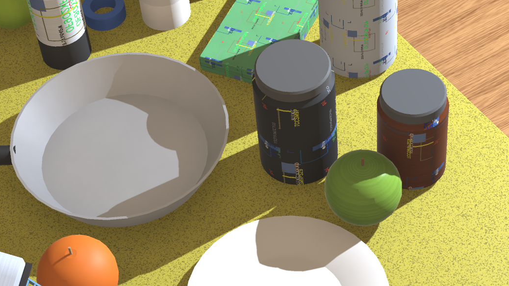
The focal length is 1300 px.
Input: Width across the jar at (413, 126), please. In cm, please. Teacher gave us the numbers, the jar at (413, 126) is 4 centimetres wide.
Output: Width-wise, the jar at (413, 126) comes in at 4 cm.
